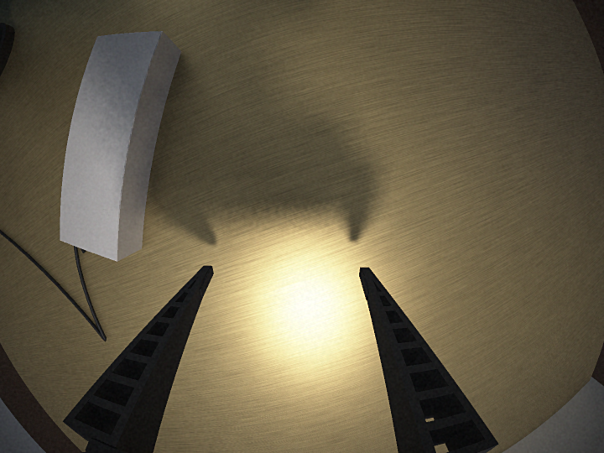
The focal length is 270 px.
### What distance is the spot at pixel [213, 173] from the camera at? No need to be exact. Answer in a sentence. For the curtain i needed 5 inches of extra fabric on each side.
The distance from the camera to the spot at pixel [213, 173] is 7 inches.

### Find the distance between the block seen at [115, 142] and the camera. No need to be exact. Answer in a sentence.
The distance from the camera to the block seen at [115, 142] is 5 inches.

